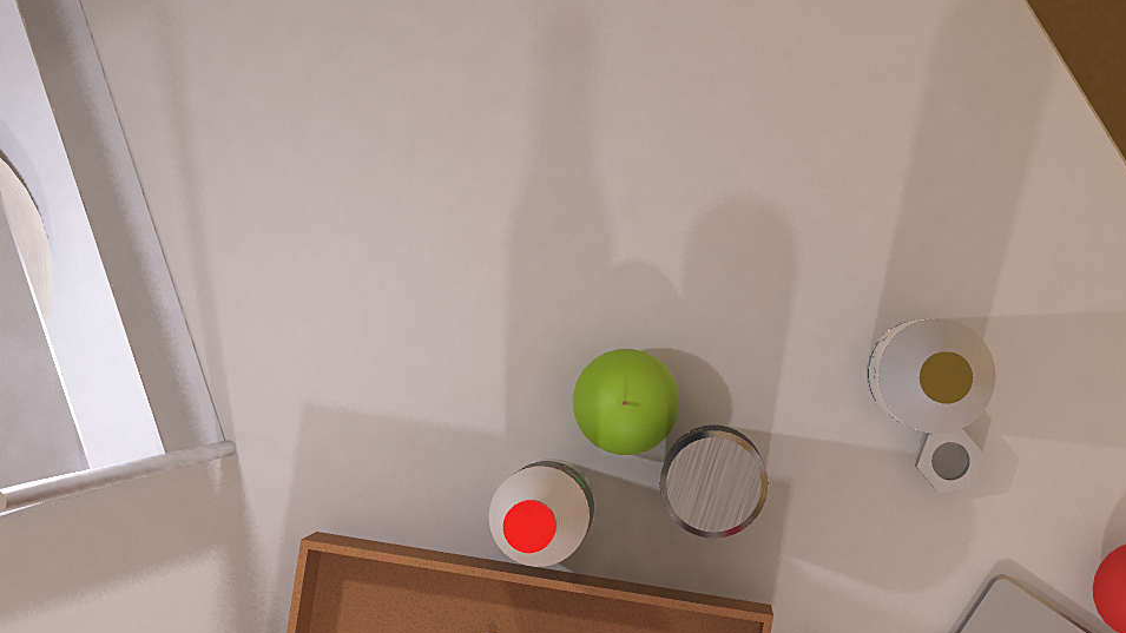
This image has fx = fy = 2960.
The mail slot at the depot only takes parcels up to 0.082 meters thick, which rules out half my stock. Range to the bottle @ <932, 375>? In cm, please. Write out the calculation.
Actual span ≈ 6.8 cm
Edge pixels: (930, 318), (930, 433)
Span in the image = 433 − 318 = 115 px
Distance from the camera = focal length × actual span ÷ span in the image = 2960 × 6.8 ÷ 115 = 175.0 cm
